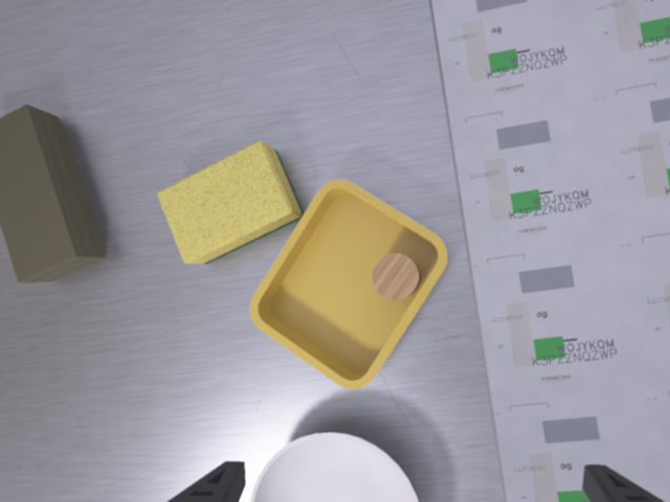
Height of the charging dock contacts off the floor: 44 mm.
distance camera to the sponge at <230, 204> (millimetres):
340
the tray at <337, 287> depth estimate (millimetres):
346
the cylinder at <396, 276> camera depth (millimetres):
311
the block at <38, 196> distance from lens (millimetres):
380
